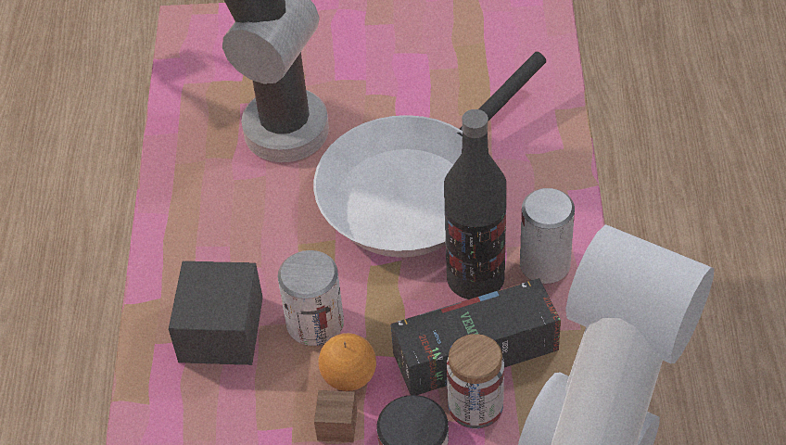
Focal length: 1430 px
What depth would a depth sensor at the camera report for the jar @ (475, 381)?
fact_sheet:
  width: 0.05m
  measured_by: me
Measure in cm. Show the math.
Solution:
Actual size ≈ 5.0 cm (given)
Edges: (447, 381), (503, 381)
Apparent size = 503 − 447 = 56 px
Distance = focal length × actual size ÷ apparent size = 1430 × 5.0 ÷ 56 = 127.7 cm
